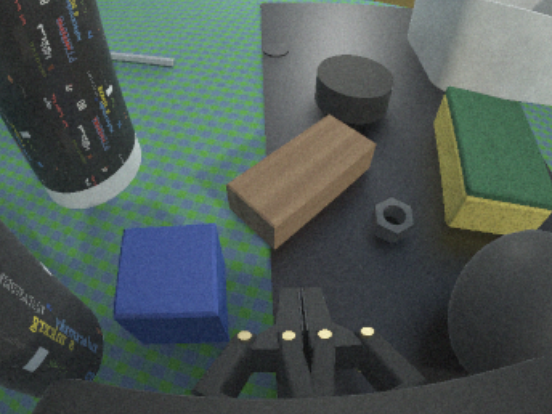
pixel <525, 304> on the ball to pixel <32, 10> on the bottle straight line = 20.2 cm
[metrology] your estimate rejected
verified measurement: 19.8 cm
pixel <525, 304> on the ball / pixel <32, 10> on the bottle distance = 19.8 cm
